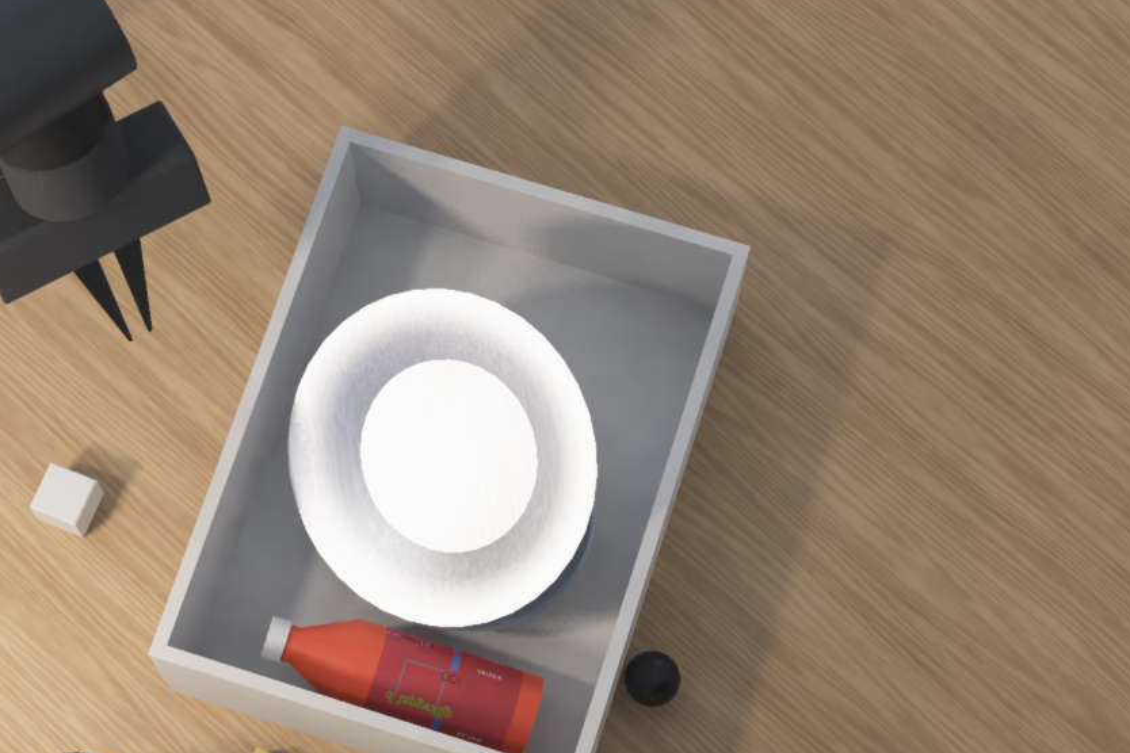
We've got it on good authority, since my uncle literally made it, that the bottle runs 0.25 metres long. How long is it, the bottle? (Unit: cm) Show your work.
Actual size ≈ 25.0 cm, as given
So the length is 25.0 cm.
